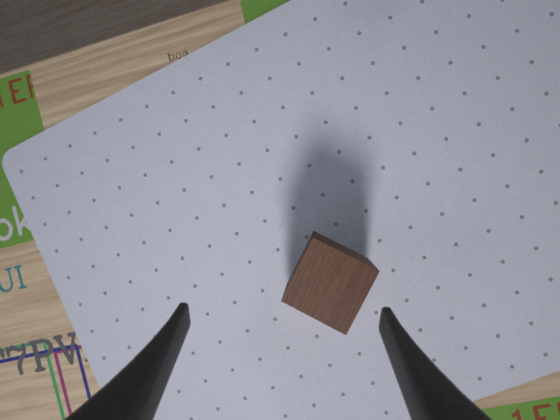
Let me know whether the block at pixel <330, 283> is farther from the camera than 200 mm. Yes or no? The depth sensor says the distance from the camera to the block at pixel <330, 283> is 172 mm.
No

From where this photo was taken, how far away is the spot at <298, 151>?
210 mm

